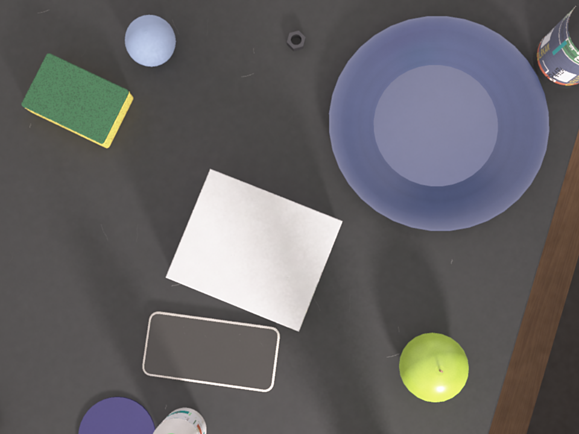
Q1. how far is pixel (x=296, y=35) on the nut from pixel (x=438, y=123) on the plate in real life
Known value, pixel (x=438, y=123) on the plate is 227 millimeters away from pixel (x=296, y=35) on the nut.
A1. That's given as 227 millimeters.

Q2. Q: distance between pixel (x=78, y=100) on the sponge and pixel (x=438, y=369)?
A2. 577 millimeters

